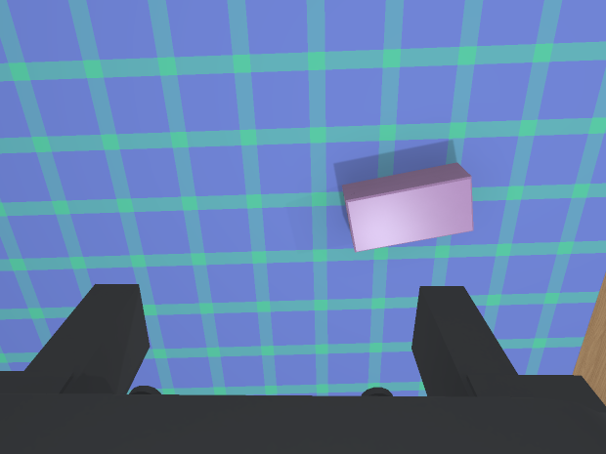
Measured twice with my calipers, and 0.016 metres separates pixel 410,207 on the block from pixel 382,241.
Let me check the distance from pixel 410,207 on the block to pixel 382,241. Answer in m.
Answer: I get 0.016 metres.
